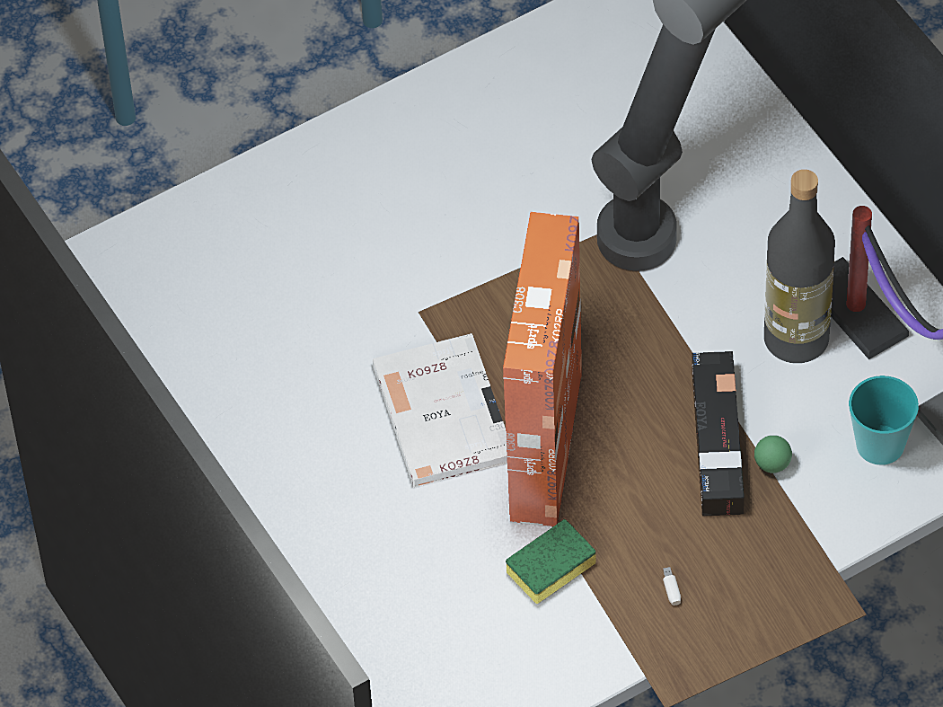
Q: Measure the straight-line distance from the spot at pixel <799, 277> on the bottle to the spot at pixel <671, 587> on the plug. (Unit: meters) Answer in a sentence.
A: I get 0.38 metres.
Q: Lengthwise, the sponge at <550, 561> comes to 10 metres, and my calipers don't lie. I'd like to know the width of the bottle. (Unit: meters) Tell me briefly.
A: Somewhere near 0.07 metres.
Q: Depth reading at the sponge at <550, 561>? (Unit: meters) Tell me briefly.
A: Approximately 4.99 metres.
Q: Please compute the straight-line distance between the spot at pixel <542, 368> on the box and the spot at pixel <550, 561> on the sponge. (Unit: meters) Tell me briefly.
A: Roughly 0.29 metres in a straight line.
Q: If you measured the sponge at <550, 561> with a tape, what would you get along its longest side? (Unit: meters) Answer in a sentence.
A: 10 metres can't be right. It looks like about 0.09 metres.
